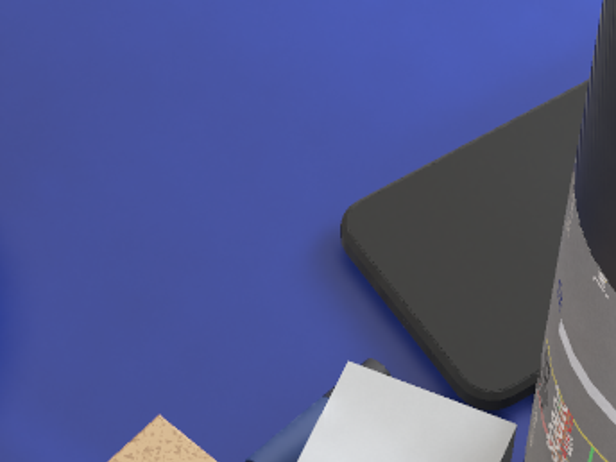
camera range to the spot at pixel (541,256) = 60 cm
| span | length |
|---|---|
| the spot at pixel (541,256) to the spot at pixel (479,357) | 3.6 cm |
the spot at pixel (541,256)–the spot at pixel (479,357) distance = 3.6 cm
